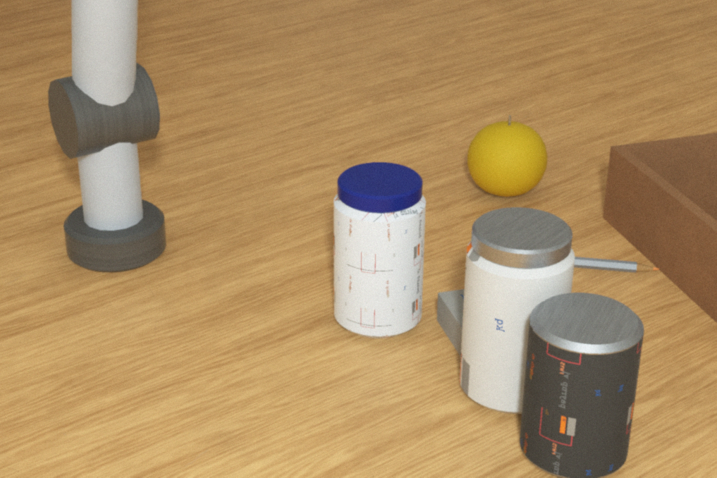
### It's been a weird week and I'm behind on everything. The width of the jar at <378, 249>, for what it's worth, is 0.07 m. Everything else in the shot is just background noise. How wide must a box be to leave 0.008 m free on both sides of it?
0.086 m

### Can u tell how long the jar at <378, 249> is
0.141 m

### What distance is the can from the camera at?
0.792 m

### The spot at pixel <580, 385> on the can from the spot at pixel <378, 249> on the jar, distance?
0.214 m

